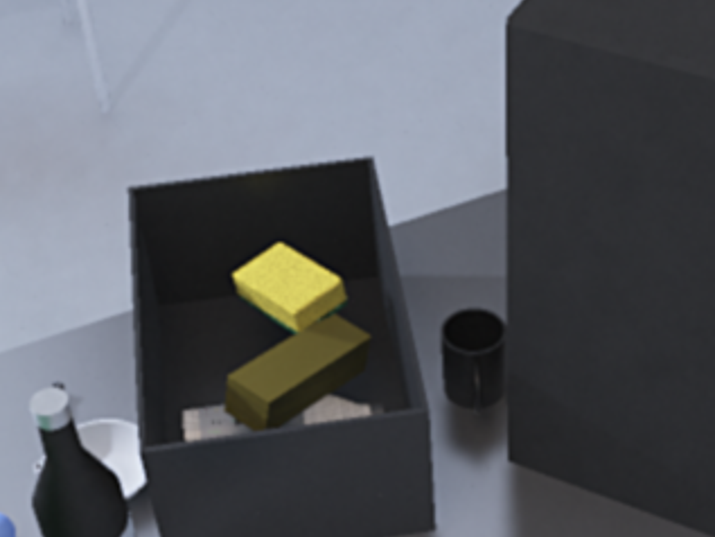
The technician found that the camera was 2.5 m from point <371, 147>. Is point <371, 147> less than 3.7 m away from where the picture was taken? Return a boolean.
True
